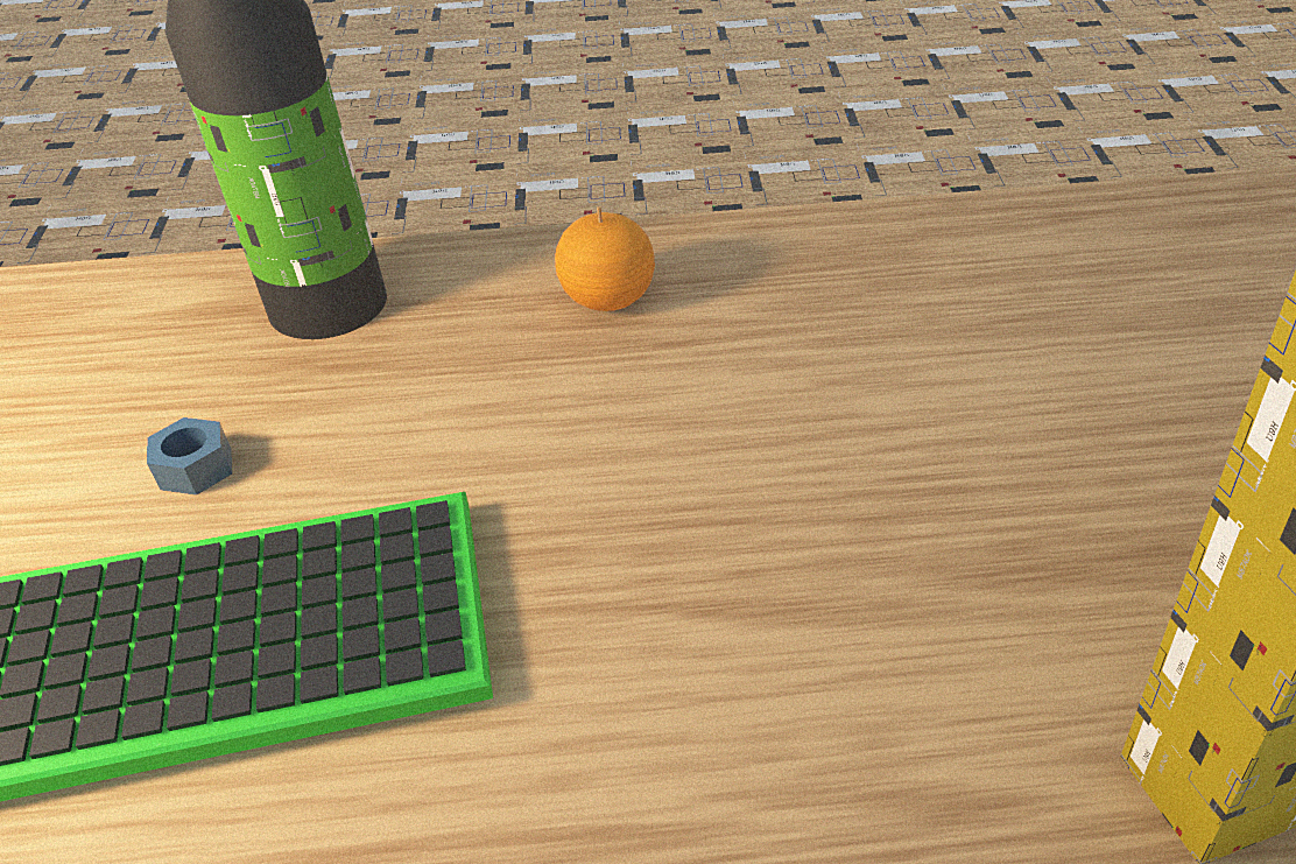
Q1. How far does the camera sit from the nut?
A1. About 0.646 metres.

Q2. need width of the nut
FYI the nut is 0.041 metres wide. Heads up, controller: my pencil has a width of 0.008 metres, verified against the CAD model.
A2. 0.041 metres.

